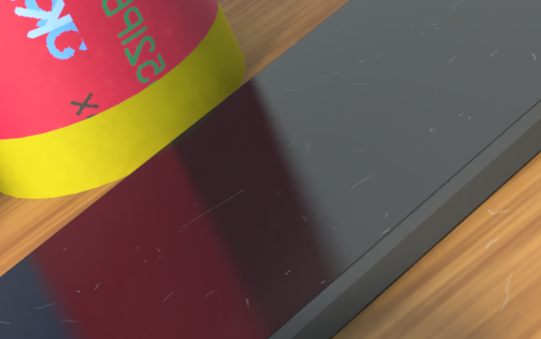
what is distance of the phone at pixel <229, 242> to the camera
368 millimetres
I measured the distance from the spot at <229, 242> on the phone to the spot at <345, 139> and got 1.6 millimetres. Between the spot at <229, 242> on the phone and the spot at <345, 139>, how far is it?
That 1.6 millimetres doesn't fit this picture. I'd estimate 32 millimetres.
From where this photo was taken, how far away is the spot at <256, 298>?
349 millimetres
